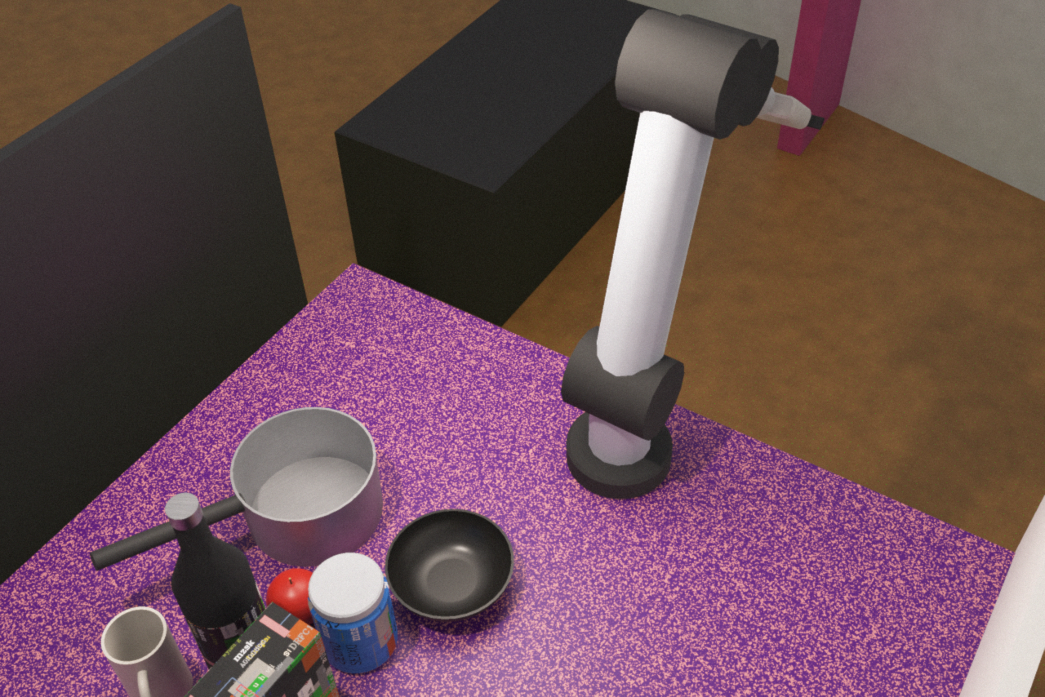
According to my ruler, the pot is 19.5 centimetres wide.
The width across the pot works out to 19.5 centimetres.
